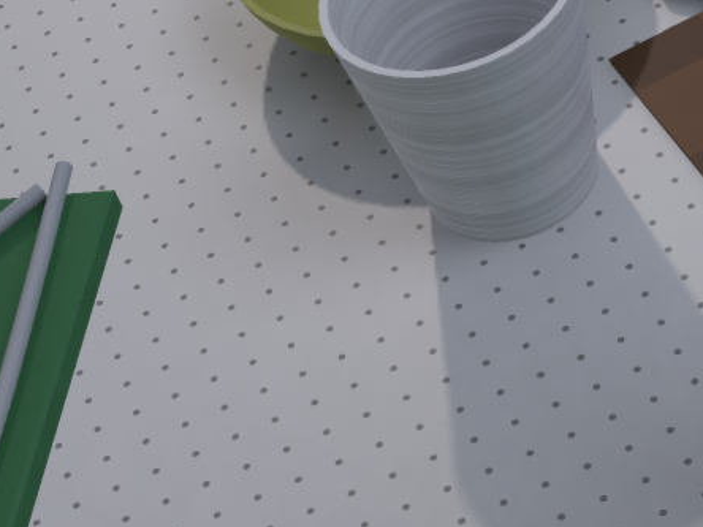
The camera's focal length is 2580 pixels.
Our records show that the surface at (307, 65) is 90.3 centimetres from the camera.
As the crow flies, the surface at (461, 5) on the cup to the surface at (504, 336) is 11.1 centimetres.
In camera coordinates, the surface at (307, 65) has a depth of 90.3 centimetres.
